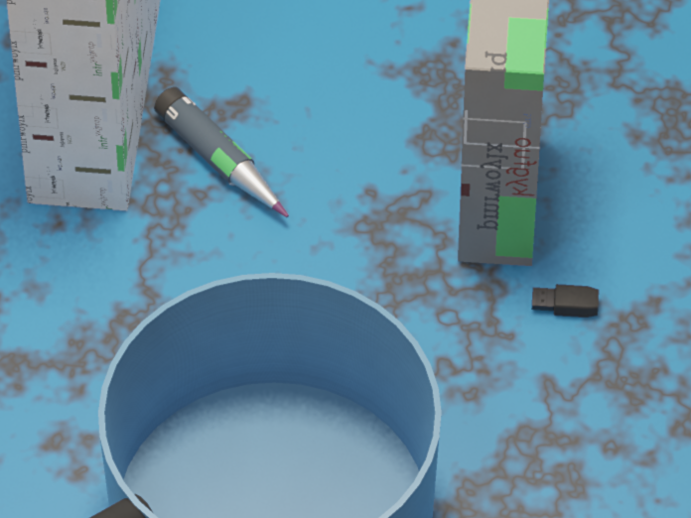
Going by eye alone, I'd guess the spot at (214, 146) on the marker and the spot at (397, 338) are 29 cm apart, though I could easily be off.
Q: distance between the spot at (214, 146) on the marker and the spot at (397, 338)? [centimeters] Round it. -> About 21 cm
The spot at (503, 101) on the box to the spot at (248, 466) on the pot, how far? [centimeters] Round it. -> About 23 cm
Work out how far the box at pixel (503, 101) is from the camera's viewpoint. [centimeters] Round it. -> About 212 cm
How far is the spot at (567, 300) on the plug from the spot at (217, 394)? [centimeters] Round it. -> About 19 cm
